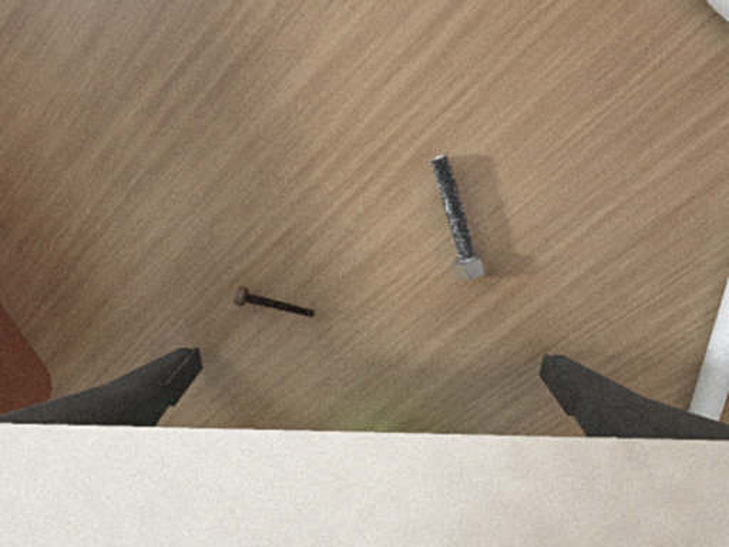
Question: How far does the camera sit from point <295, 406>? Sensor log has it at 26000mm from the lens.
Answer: 26000mm can't be right. It looks like about 117mm.

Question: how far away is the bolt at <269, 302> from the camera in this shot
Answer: That's 99mm.

